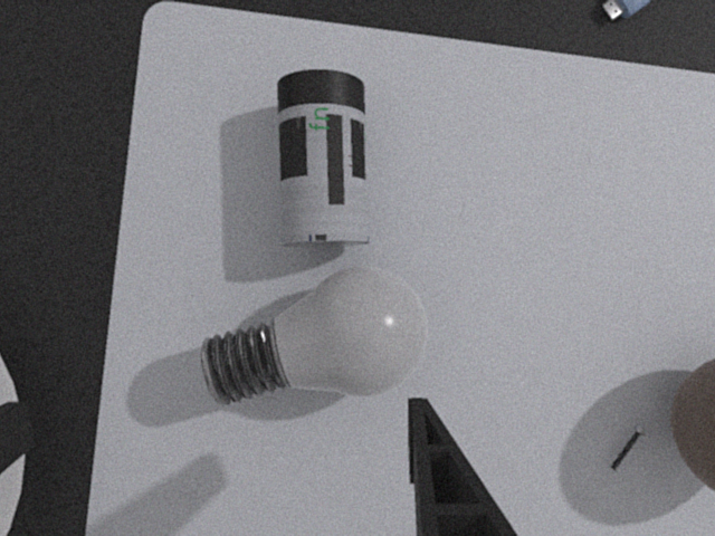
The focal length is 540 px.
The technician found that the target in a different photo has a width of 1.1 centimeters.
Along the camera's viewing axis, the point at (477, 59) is 22.5 centimeters out.
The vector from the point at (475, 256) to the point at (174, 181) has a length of 12.6 centimeters.
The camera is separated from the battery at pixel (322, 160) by 19 centimeters.
